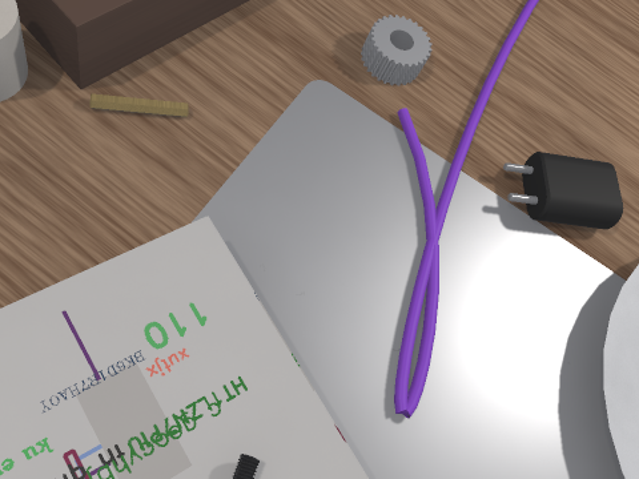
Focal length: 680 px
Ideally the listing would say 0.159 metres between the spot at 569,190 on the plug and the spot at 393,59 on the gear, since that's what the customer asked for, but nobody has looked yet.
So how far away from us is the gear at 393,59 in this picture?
Approximately 0.379 metres
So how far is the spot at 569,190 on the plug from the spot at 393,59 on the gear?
Approximately 0.119 metres
